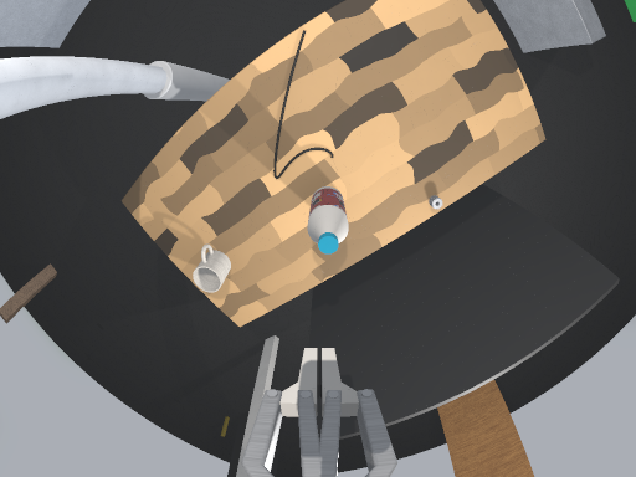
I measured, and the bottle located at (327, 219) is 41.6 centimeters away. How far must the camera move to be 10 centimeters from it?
It works out to 31.6 centimeters.
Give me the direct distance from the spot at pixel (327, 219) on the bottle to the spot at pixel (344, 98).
Straight line: 25.3 centimeters.
